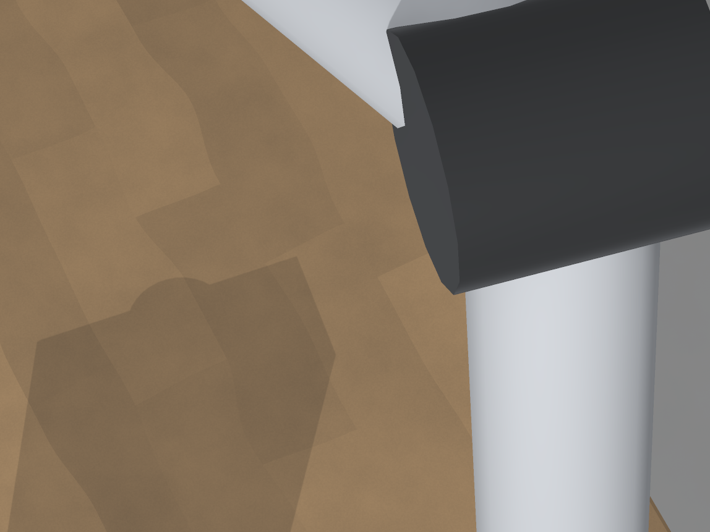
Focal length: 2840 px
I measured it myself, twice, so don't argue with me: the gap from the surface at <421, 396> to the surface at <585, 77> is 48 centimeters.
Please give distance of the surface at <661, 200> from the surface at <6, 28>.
Straight line: 57.3 centimeters.

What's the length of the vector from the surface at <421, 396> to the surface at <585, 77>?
Using the given value, 48 centimeters.

